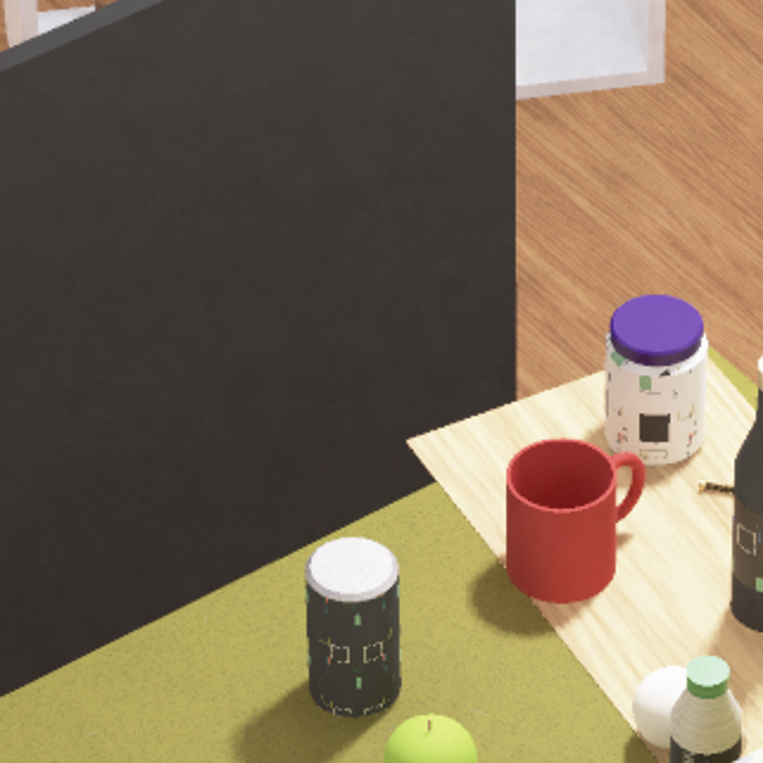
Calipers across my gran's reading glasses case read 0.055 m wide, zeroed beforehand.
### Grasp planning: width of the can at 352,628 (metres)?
about 0.06 m

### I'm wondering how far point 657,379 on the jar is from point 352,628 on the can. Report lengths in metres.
about 0.35 m

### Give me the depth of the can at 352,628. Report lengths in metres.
about 4.14 m

